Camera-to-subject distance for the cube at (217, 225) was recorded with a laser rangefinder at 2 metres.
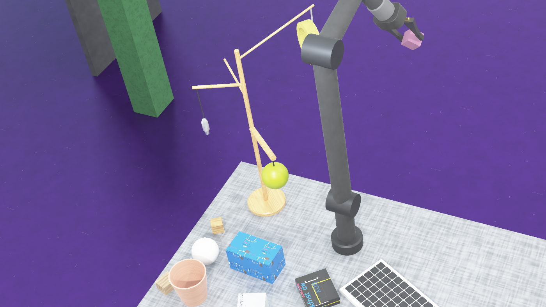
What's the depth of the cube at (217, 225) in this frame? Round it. 2 metres.
